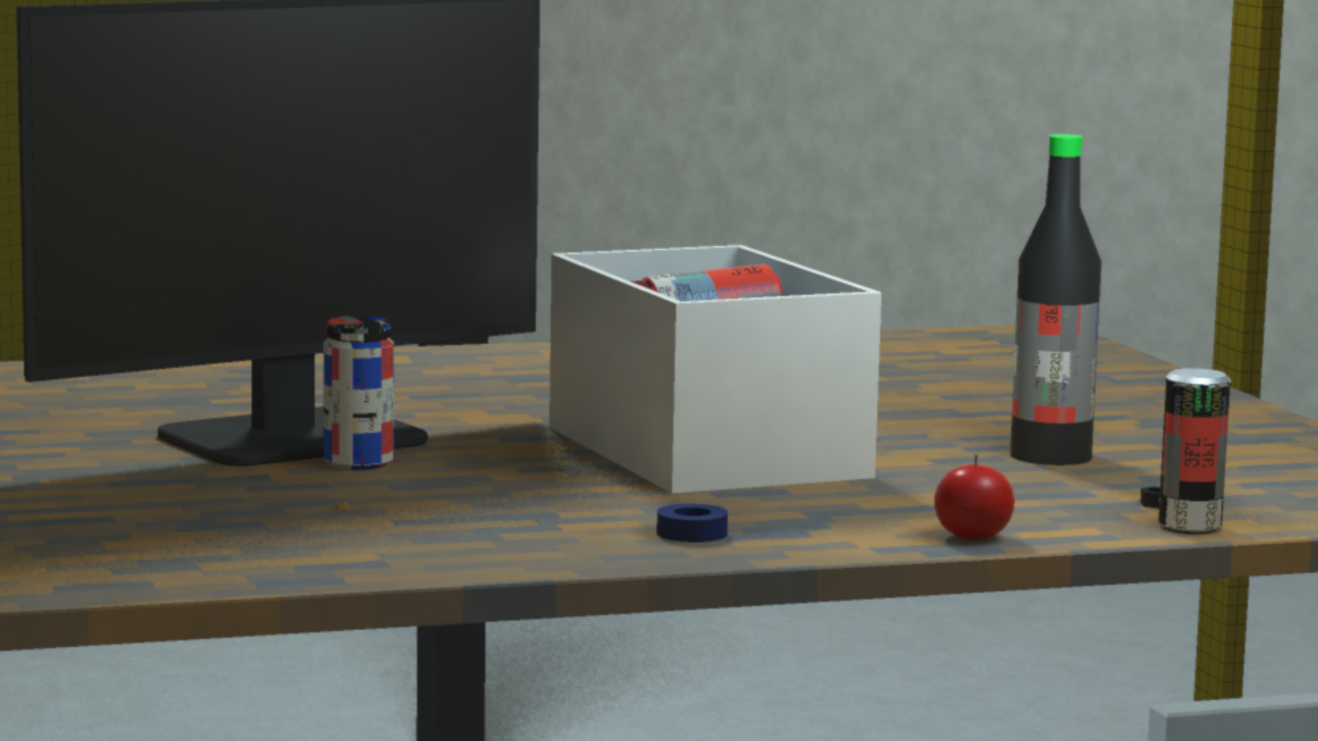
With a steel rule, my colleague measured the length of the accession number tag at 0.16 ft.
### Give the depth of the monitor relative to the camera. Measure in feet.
That's 9.6 ft.

